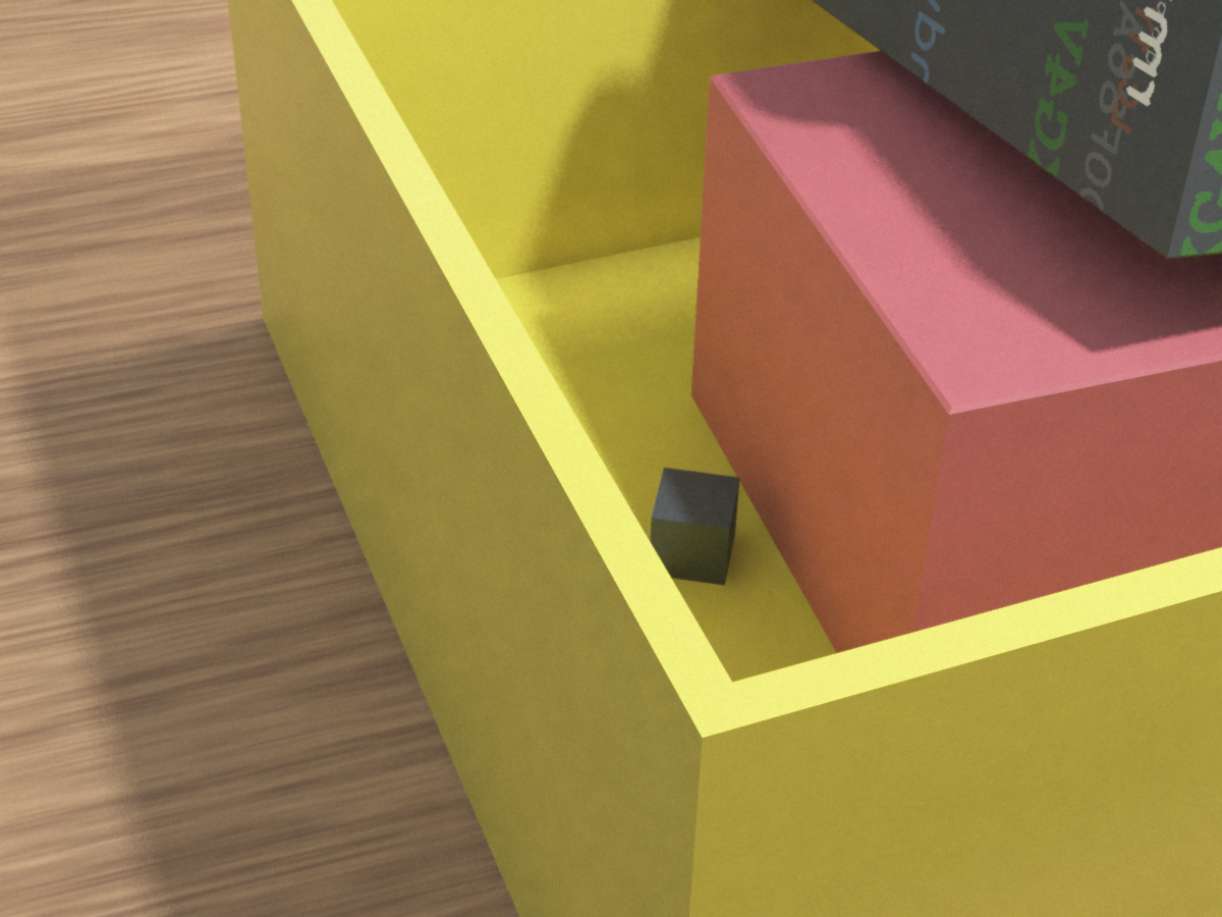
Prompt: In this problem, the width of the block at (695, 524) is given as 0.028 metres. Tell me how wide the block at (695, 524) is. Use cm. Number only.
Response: 2.8

